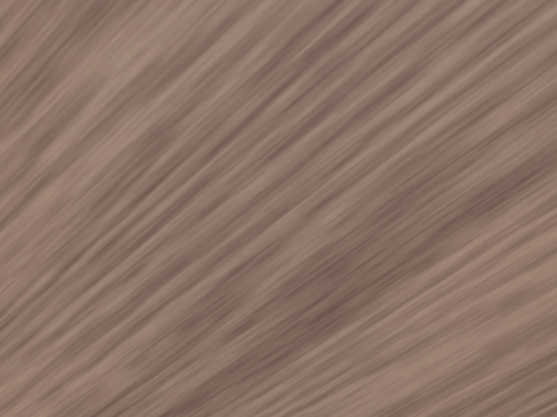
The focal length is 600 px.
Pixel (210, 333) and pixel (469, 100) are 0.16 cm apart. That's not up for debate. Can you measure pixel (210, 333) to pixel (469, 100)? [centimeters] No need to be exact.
0.16 cm can't be right. It looks like about 13 cm.

